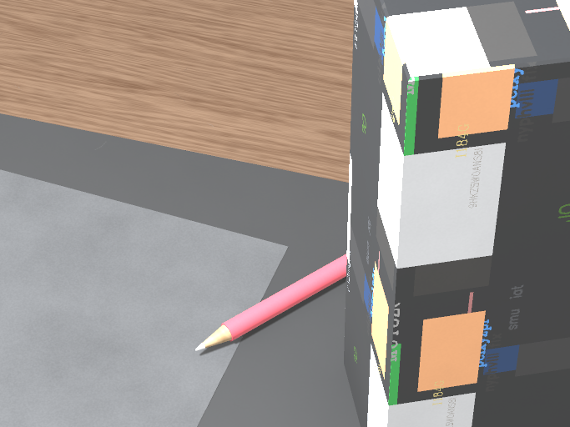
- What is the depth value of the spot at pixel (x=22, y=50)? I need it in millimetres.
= 1867
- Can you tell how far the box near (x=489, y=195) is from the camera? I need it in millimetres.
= 487
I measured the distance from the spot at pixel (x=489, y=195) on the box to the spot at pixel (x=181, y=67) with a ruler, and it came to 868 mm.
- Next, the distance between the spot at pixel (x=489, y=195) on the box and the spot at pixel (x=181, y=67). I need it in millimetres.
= 868
